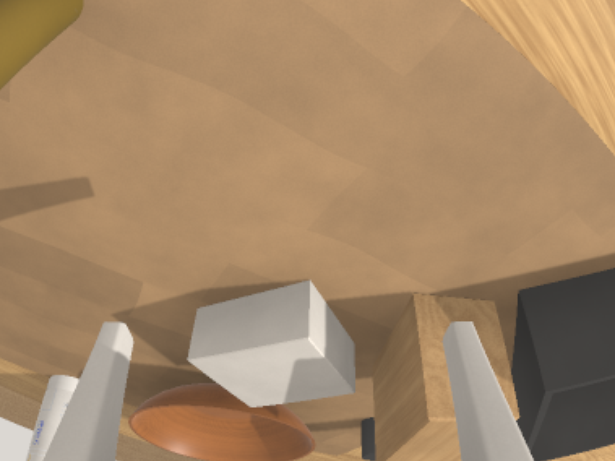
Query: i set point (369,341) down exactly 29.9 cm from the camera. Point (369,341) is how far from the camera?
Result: The depth at point (369,341) is 29.9 cm.
